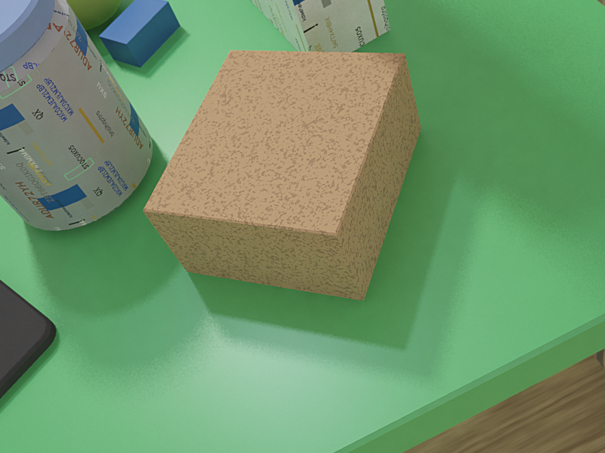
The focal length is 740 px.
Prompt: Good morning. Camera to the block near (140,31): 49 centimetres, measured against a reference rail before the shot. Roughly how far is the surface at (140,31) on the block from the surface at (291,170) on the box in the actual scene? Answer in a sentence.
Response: I get 21.6 centimetres.

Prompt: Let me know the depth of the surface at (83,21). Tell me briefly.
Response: 51.8 centimetres from the camera.

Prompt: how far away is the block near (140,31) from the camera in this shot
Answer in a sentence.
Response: You said it's 49 centimetres.

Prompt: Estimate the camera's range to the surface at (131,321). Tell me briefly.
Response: Depth: 37.4 centimetres.

